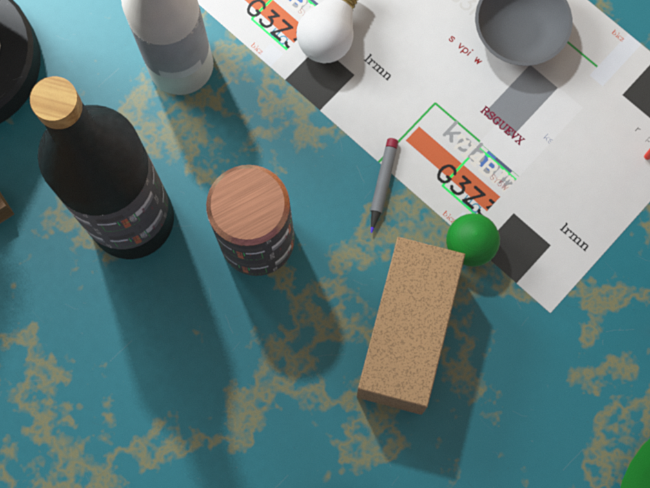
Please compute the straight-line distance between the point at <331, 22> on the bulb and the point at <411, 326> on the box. approx. 28.1 cm
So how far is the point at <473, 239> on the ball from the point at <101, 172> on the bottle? approx. 32.9 cm
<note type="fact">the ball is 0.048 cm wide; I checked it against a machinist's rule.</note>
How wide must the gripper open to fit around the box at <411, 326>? approx. 5.7 cm
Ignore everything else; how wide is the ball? I think there's been a mix-up: it looks like 4.5 cm, not 0.048 cm.
